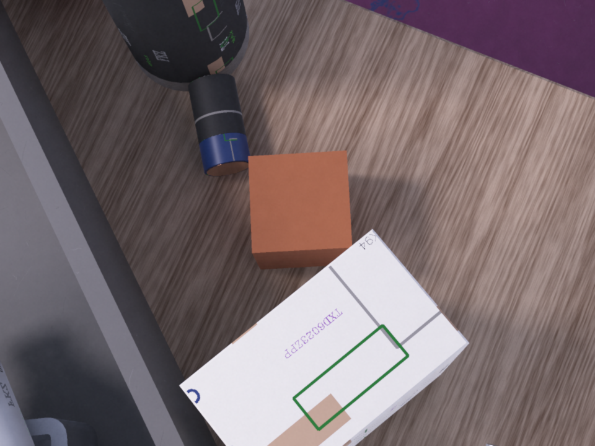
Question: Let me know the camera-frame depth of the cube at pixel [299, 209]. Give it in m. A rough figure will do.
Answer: 0.57 meters.

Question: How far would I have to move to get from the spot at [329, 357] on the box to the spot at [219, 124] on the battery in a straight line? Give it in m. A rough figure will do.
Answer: 0.2 meters.

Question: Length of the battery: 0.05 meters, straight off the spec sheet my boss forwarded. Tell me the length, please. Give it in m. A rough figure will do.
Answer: 0.05 meters.

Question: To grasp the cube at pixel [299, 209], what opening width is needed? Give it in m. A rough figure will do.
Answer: 0.05 meters.

